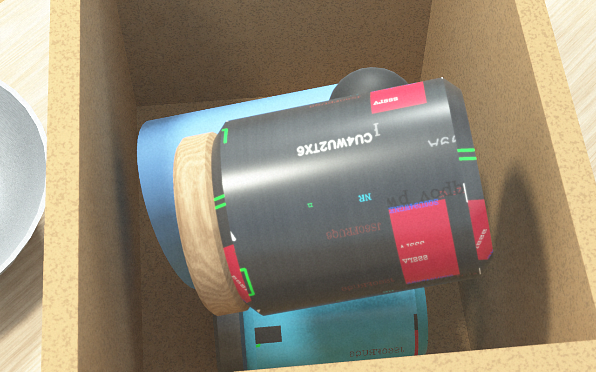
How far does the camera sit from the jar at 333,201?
Approx. 41.4 centimetres.
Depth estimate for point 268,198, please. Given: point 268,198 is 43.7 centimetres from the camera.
43.7 centimetres.
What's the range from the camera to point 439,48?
Approx. 67.2 centimetres.
